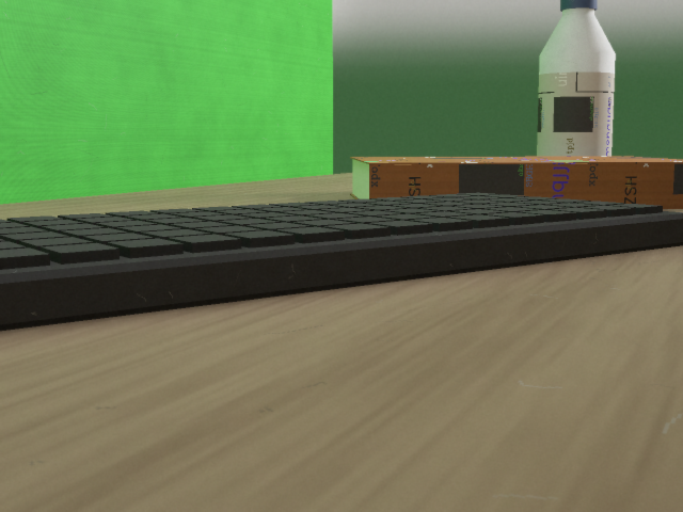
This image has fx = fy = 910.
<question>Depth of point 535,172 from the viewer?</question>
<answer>It's 22.5 inches away.</answer>
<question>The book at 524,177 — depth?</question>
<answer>It's about 22.5 inches away.</answer>
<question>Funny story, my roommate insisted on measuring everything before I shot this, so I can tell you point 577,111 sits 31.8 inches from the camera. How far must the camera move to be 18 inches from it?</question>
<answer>It works out to 13.8 inches.</answer>
